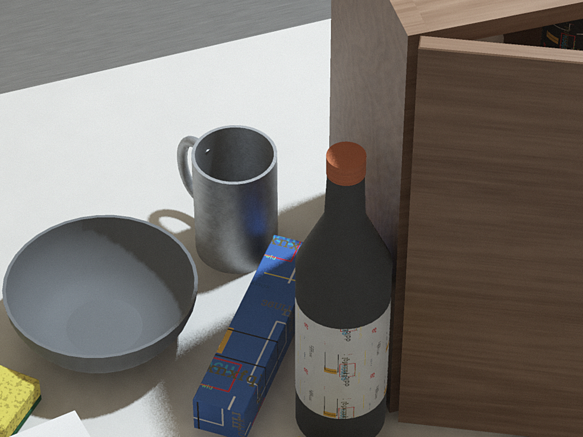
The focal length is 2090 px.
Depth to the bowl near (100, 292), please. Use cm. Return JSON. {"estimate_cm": 185}
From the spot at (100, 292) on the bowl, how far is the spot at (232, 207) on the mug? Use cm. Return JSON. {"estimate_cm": 14}
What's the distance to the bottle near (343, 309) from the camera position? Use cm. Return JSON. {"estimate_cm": 161}
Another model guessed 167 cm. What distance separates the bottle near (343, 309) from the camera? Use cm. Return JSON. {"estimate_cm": 161}
